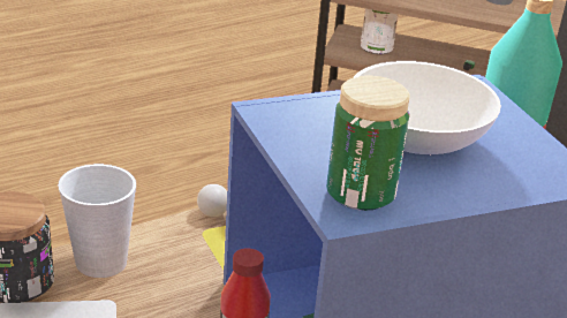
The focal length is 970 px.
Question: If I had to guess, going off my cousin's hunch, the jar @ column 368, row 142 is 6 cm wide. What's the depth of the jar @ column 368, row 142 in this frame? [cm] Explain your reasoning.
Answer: Physical span ≈ 6.3 cm
Edge pixels: (332, 137), (403, 149)
Span in pixels = √((403 − 332)² + (149 − 137)²) = 72 px
Distance = focal length × physical span / span in pixels = 970 × 6.3 / 72 = 84.9 cm
